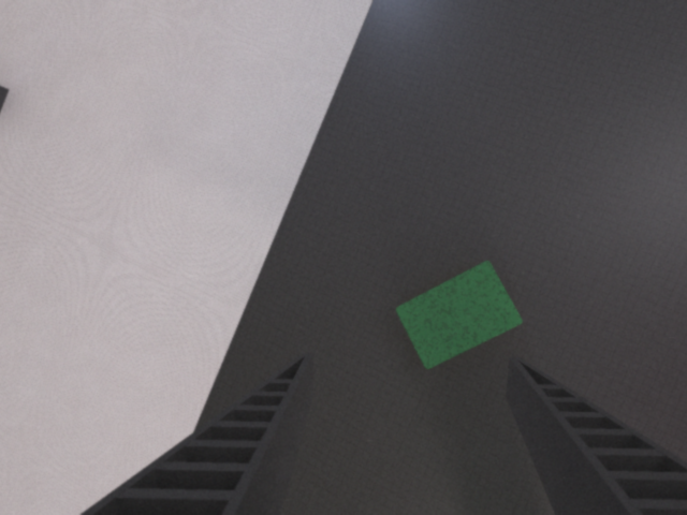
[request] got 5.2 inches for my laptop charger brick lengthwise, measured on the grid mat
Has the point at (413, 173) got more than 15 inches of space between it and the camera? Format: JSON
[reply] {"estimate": true}
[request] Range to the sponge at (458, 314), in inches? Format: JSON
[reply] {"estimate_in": 15.9}
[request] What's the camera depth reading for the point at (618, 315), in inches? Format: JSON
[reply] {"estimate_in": 15.4}
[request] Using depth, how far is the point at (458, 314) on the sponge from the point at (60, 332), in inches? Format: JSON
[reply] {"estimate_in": 61.5}
